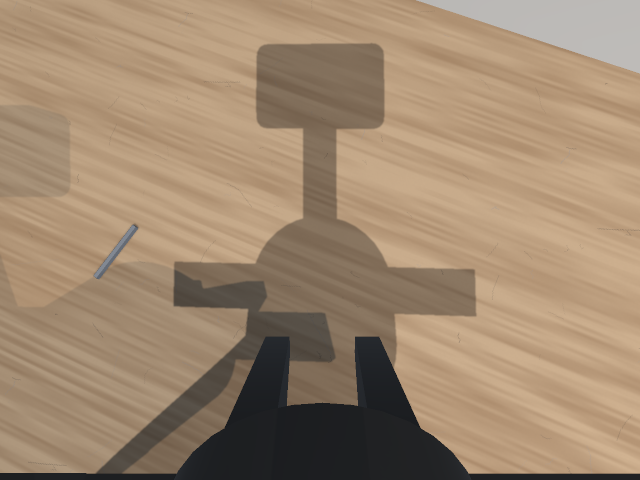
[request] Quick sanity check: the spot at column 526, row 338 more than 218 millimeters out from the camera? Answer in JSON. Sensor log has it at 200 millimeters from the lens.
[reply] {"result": false}
